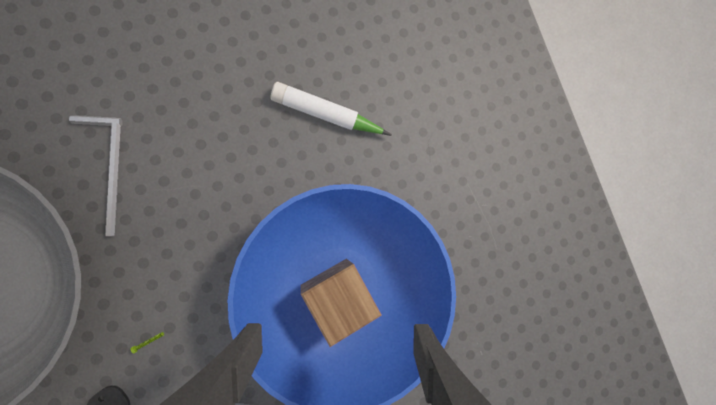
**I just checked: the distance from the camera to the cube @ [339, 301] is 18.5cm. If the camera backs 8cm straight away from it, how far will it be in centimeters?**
26.5

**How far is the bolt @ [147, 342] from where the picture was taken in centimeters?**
19.8

